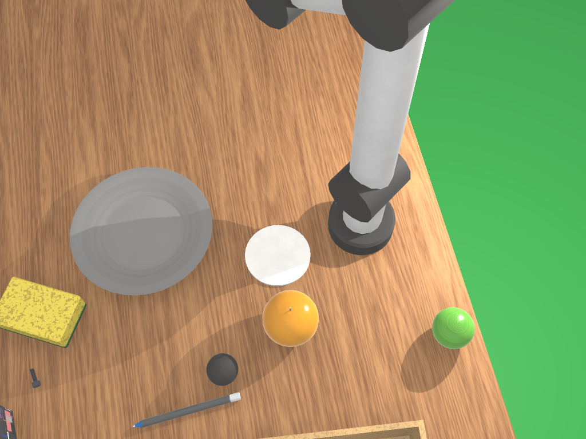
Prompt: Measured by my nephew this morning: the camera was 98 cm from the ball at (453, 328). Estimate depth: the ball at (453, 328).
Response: 98 cm

